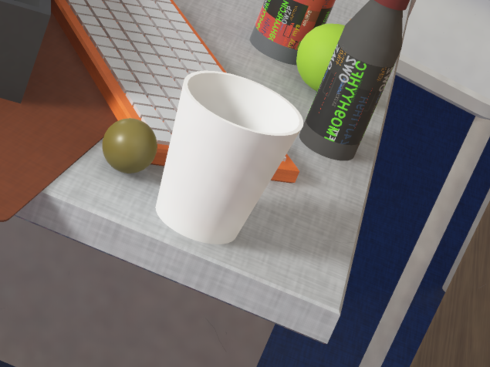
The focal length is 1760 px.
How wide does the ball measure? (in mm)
About 39 millimetres across.
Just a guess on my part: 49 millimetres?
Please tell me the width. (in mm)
It's about 39 millimetres across.
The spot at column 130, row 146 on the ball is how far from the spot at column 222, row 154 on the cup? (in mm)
~94 millimetres
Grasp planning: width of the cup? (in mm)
Around 74 millimetres, I'd say.
